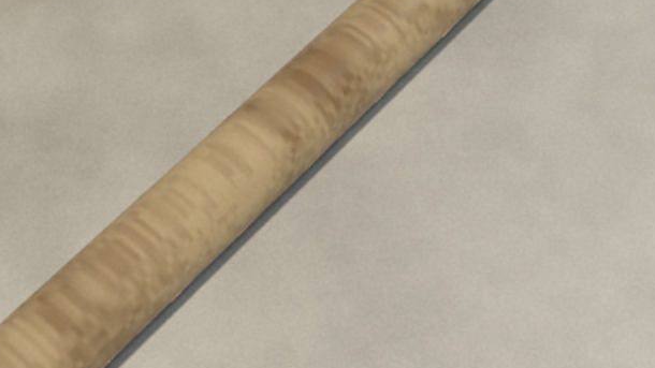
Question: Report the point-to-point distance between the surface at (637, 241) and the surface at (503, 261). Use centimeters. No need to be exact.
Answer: Approx. 4 cm.

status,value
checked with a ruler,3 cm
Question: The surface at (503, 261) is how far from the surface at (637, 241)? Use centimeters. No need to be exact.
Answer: 3 cm.

